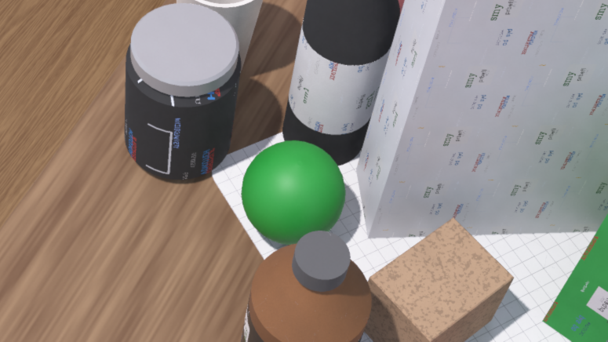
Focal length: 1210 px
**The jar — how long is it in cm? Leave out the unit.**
12.4

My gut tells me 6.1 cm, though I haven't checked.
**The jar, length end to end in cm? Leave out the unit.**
12.4

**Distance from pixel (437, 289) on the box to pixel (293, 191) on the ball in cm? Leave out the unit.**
10.8

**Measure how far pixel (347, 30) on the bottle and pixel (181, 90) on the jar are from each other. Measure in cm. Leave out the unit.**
11.1

